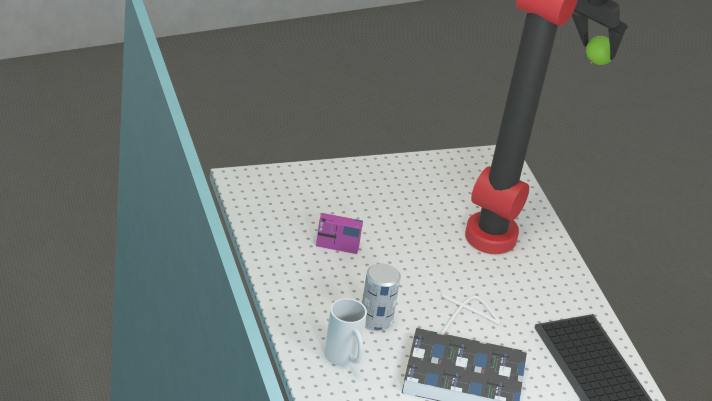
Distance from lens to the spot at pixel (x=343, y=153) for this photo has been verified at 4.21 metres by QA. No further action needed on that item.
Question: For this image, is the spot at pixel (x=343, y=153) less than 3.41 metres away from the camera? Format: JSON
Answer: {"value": false}

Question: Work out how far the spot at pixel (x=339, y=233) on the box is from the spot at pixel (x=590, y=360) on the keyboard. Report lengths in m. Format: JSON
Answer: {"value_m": 0.45}

